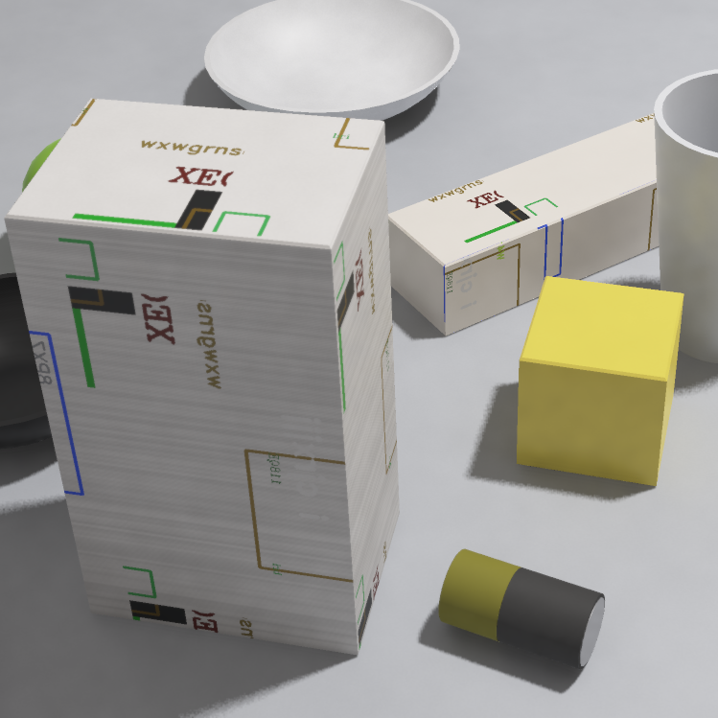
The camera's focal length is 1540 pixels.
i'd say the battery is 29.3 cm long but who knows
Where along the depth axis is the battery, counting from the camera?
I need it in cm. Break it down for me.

Physical size ≈ 5.3 cm
Edge pixels: (444, 582), (598, 633)
Apparent size = sqrt((598 - 444)^2 + (633 - 582)^2) = 162 px
Distance from the camera = focal length * physical size / apparent size = 1540 * 5.3 / 162 = 50.4 cm
